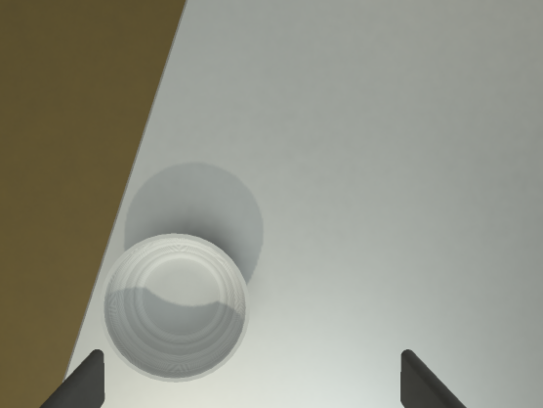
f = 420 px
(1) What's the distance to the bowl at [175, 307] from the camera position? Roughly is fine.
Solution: 32 centimetres
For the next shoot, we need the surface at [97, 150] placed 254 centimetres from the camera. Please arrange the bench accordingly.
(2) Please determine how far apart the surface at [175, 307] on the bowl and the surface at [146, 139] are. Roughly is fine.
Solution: 13 centimetres
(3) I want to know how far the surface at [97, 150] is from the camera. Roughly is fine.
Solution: 116 centimetres
